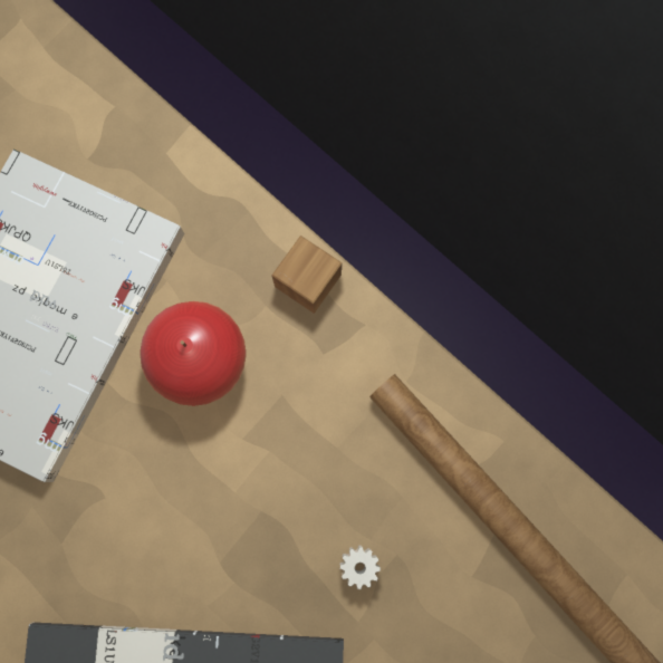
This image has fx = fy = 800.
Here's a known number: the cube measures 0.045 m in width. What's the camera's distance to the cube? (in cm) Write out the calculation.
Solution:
Physical size = 4.5 cm (given)
Endpoints: (285, 258), (329, 289)
Size in pixels = √((329 - 285)² + (289 - 258)²) = 54 px
Distance from the camera = focal length · physical size / size in pixels = 800 · 4.5 / 54 = 66.7 cm
